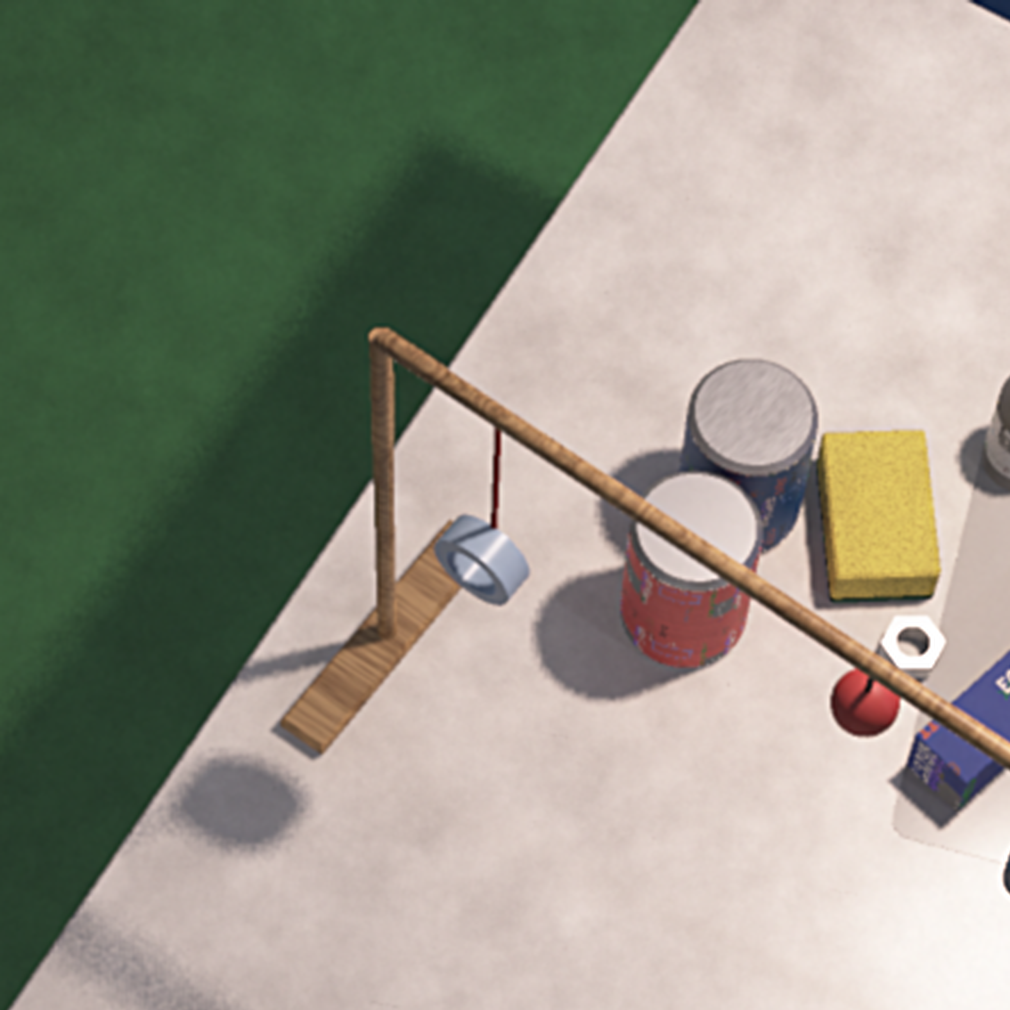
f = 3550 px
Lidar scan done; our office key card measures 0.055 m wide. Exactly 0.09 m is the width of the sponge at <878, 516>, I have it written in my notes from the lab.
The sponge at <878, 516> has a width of 0.09 m.
